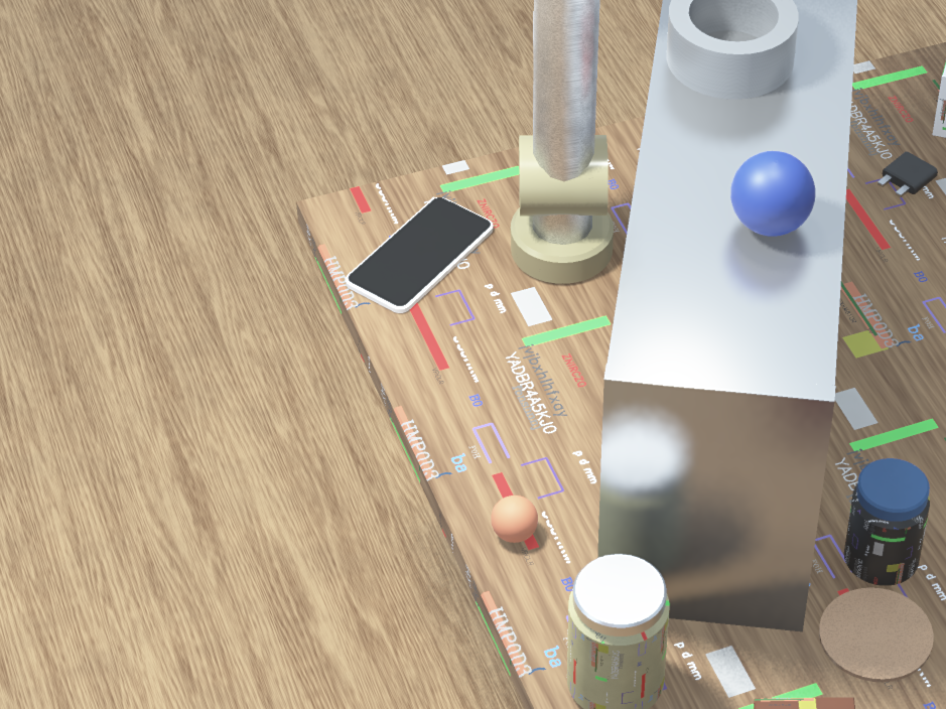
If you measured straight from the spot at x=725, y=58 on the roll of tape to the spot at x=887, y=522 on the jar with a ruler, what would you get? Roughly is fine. Around 0.4 m, point to point.
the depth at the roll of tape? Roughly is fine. 2 m or so.
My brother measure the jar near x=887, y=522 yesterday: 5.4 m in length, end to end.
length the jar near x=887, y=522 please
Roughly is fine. That 5.4 m doesn't fit this picture. I'd estimate 0.1 m.
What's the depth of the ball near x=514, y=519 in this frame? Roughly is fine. Around 2 m.
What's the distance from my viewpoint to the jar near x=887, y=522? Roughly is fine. I'd estimate 1.9 m.
